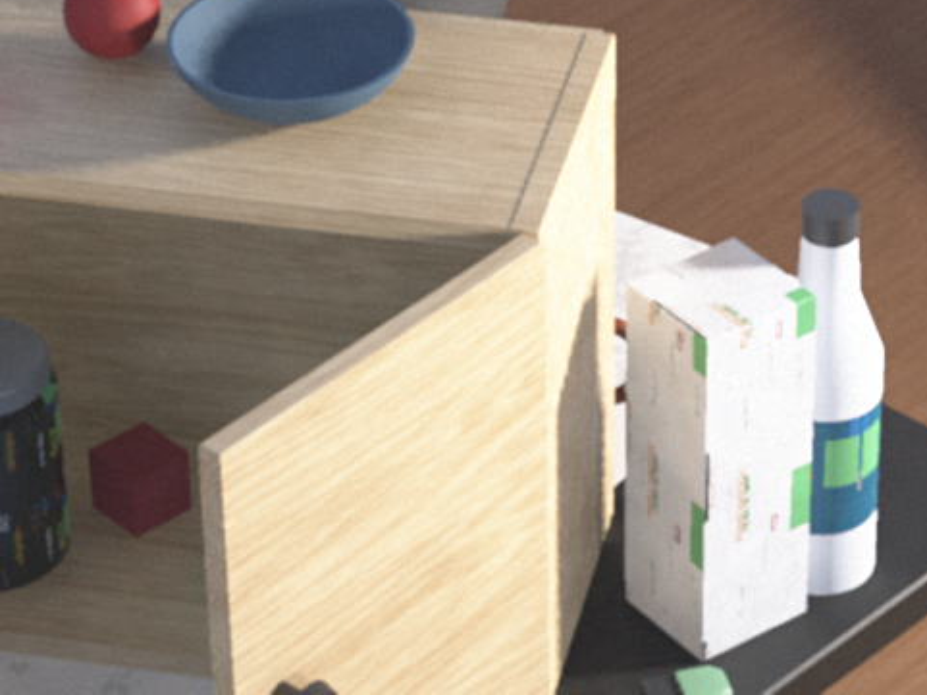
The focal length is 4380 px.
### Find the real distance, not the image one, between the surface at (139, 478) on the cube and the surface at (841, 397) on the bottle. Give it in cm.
about 38cm

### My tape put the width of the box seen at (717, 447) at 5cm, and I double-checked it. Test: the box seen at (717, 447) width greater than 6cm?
nope

